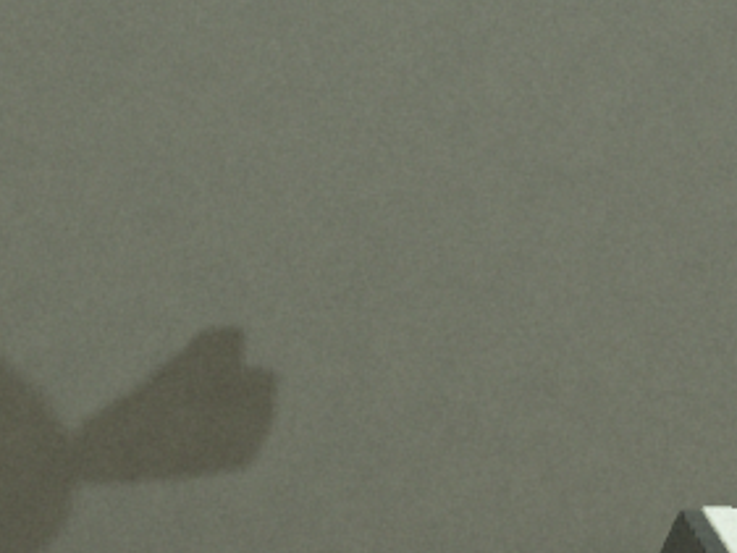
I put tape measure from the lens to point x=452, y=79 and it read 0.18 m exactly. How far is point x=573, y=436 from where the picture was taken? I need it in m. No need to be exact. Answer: The camera is 0.23 m from point x=573, y=436.
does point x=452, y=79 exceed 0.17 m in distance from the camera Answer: yep
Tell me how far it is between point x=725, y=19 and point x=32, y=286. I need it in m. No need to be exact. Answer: It comes to 0.14 m.
